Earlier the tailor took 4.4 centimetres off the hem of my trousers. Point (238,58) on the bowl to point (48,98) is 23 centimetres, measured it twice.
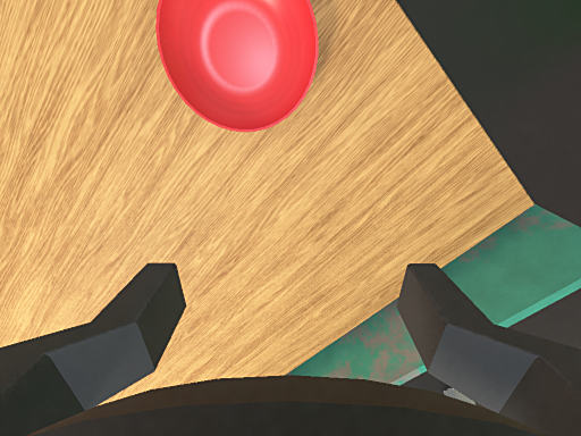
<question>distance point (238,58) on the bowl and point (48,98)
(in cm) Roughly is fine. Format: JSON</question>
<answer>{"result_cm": 23}</answer>
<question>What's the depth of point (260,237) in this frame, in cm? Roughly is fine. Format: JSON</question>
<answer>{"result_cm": 41}</answer>
